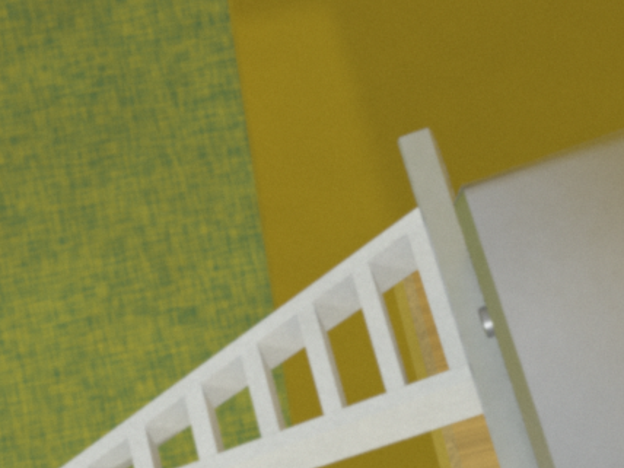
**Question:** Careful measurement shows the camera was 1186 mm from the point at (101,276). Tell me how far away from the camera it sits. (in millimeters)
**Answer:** 1186 mm

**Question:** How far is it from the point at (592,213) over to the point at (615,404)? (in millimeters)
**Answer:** ~26 mm

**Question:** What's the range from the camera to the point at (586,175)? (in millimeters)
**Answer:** ~317 mm

